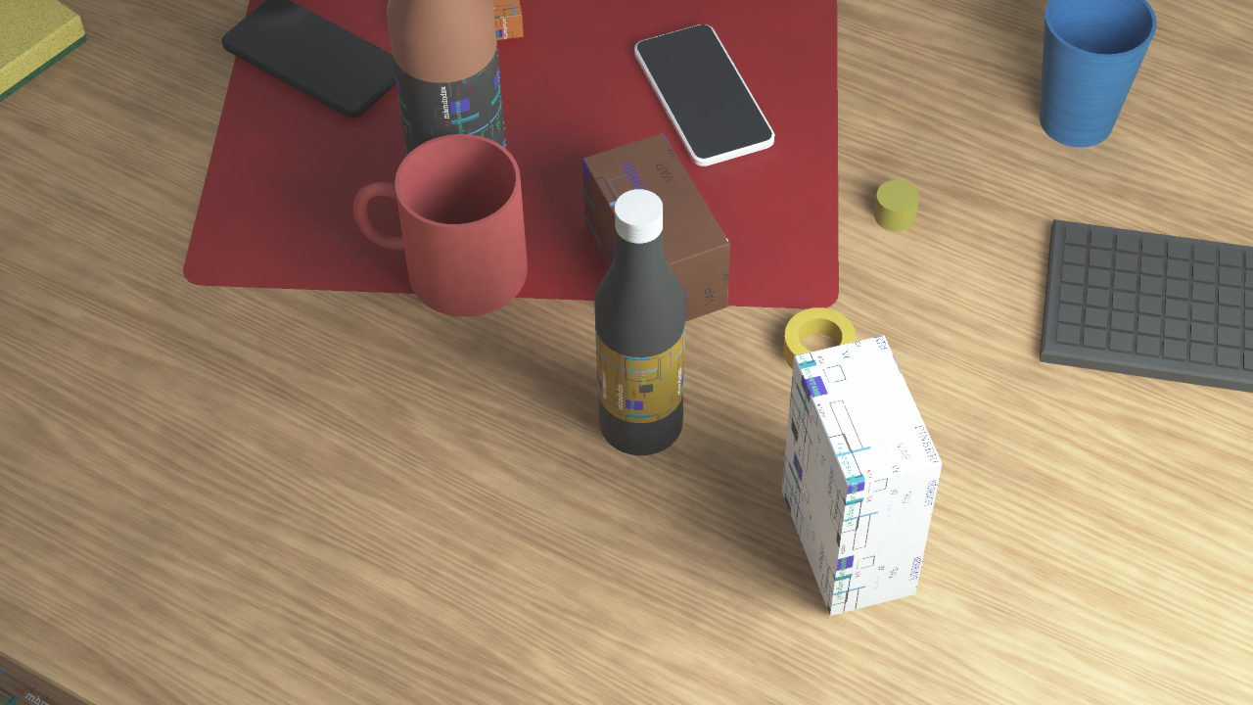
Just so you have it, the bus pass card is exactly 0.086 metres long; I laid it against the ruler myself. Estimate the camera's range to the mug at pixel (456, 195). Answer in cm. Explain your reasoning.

True size ≈ 10.3 cm
Edge pixels: (407, 266), (520, 181)
Apparent size = √((520 − 407)² + (266 − 181)²) = 141 px
Focal length ≈ 2020 px
Depth = focal length × true size / apparent size = 2020 × 10.3 / 141 = 147.6 cm
